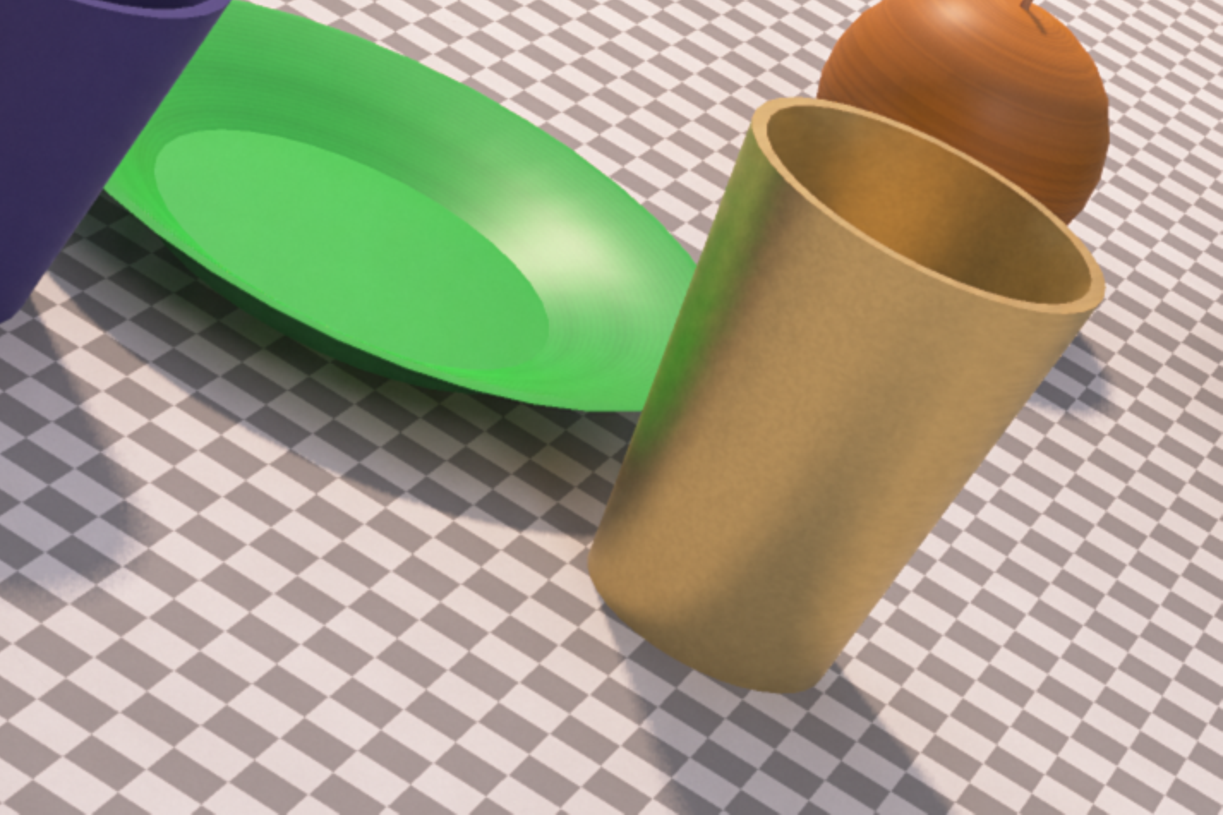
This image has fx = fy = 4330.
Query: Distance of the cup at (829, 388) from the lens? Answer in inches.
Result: 31.2 inches.
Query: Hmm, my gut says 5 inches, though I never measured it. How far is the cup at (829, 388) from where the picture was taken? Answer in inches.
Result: 31.2 inches.
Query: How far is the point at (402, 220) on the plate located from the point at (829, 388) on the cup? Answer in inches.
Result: 6.8 inches.
